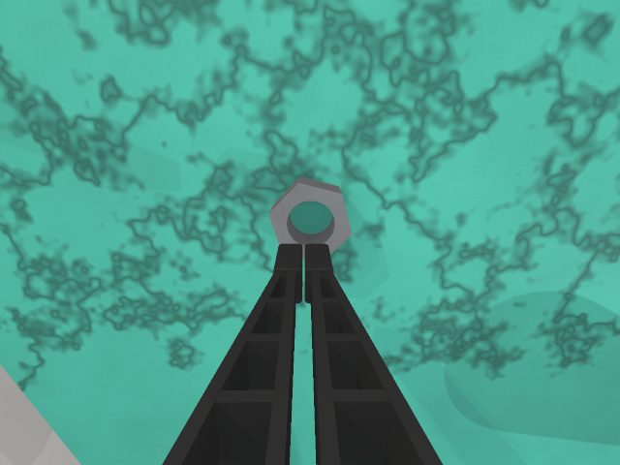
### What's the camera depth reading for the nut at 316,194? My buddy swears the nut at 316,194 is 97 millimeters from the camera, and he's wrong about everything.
138 millimeters

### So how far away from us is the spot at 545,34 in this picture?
133 millimeters

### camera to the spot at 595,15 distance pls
131 millimeters

